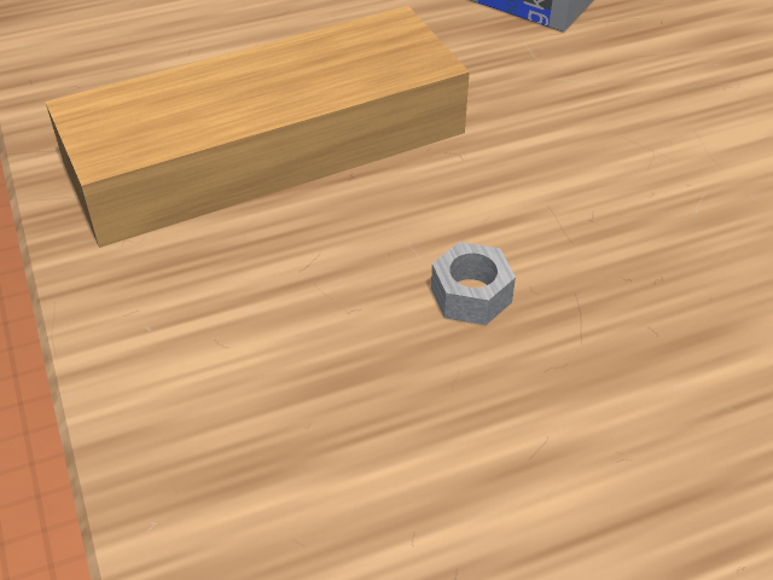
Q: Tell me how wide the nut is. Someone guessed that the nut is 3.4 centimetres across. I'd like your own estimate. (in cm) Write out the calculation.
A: Depth ≈ 22.3 cm
Edge pixels: (431, 276), (513, 290)
Size in the image = sqrt((513 - 431)^2 + (290 - 276)^2) = 83 px
Focal length ≈ 1020 px
Physical size = depth * size in the image / focal length = 22.3 * 83 / 1020 = 1.8 cm
